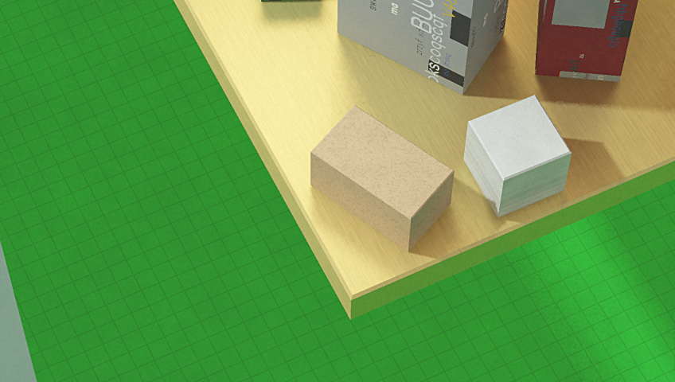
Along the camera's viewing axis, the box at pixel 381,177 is 127 centimeters out.
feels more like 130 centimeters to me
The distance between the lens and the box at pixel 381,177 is 127 centimeters.
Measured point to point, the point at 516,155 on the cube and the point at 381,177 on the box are 8 centimeters apart.
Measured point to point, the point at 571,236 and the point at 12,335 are 121 centimeters apart.
